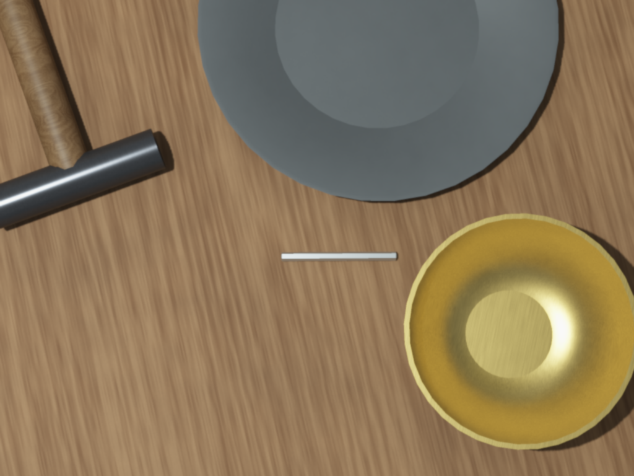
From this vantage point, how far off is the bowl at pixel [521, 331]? Roughly 0.816 m.
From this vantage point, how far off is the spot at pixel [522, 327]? Roughly 0.816 m.
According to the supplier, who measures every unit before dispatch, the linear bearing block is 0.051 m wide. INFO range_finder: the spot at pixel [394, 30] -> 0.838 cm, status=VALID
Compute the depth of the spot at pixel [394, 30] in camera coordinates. I think there's been a mix-up: it looks like 0.838 m, not 0.838 cm.
